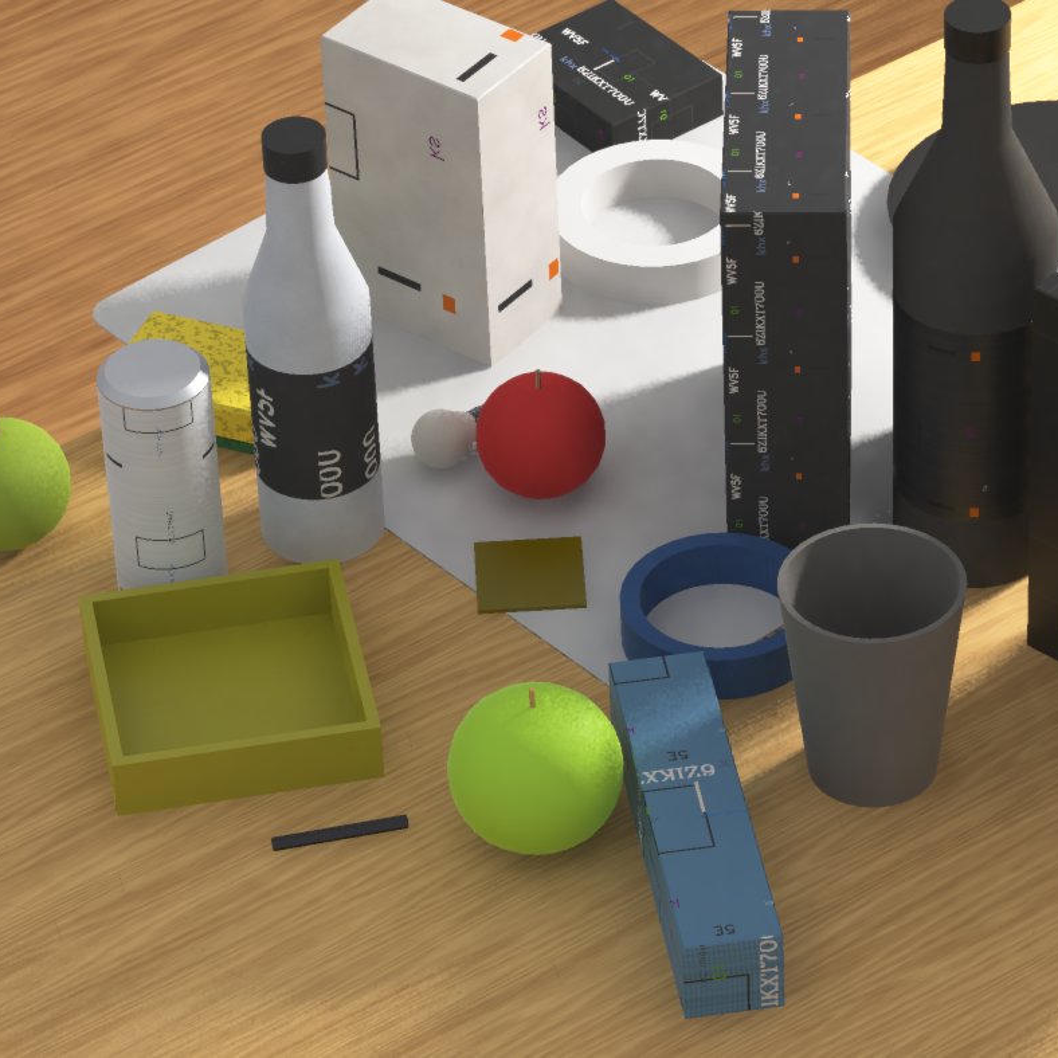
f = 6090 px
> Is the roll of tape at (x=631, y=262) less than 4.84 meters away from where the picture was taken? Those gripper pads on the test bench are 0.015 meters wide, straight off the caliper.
yes
